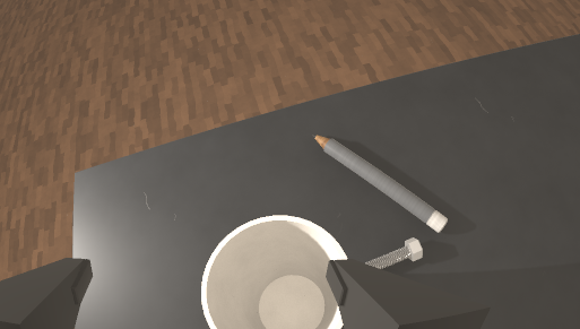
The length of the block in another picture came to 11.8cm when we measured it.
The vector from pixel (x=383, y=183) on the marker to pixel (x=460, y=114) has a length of 11.9cm.
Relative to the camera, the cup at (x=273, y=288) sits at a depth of 27.9cm.
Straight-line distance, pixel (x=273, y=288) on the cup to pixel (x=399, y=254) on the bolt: 10.2cm.
